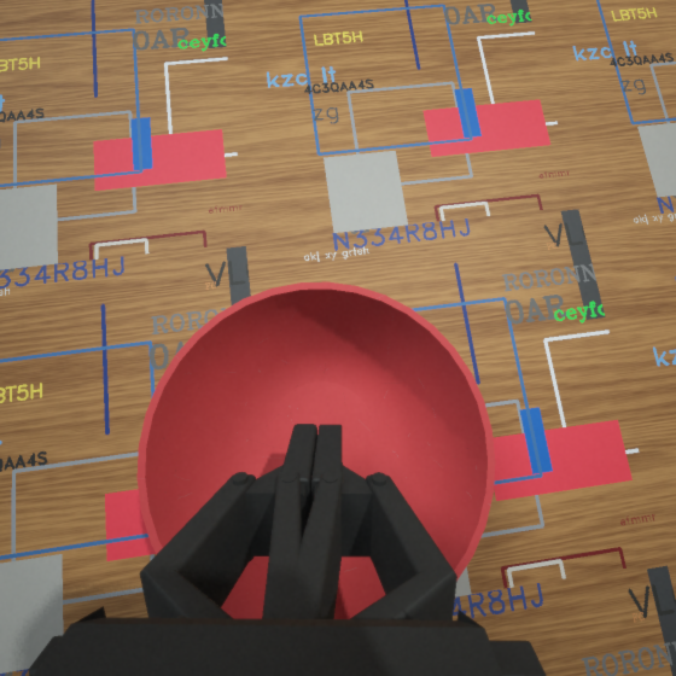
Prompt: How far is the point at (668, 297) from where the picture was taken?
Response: ~7.5 in.

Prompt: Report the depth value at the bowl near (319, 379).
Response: ~6.8 in.

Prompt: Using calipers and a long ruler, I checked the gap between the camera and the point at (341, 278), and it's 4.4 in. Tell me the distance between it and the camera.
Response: 4.4 in.

